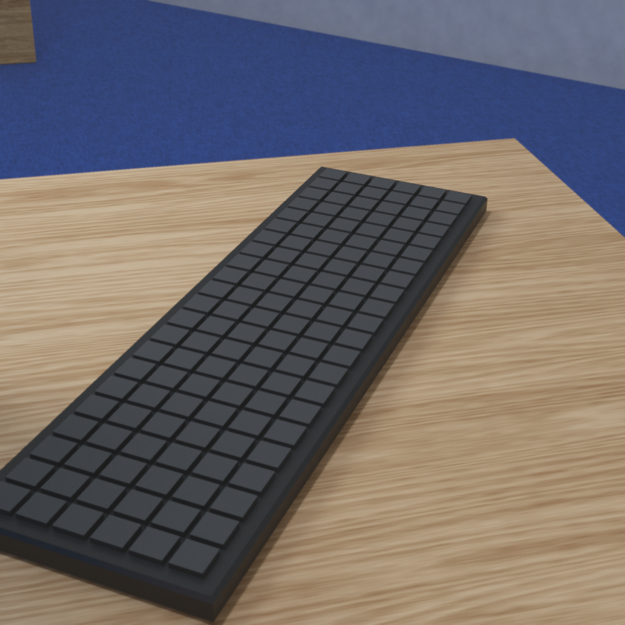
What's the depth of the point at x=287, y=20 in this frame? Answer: roughly 371 cm
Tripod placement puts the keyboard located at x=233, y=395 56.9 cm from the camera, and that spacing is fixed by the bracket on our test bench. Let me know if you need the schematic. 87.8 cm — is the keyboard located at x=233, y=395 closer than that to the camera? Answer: yes
